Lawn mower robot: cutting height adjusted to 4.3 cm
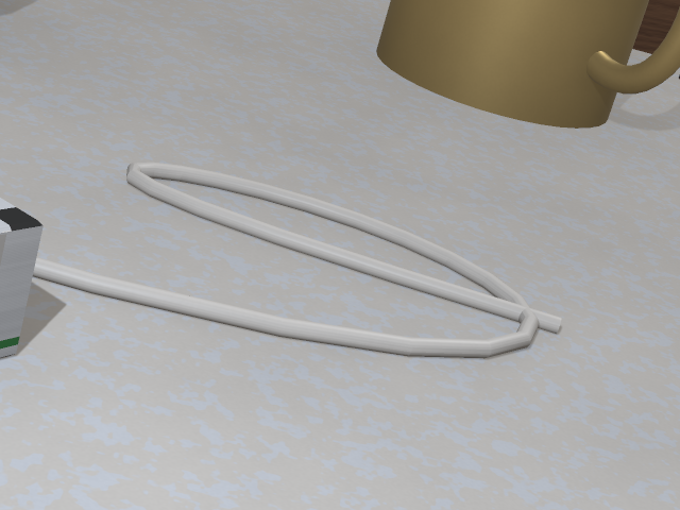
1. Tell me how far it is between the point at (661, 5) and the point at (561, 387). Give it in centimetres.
332.2 cm
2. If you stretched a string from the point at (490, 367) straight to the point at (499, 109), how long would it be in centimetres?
21.8 cm
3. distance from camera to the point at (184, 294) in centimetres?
32.6 cm
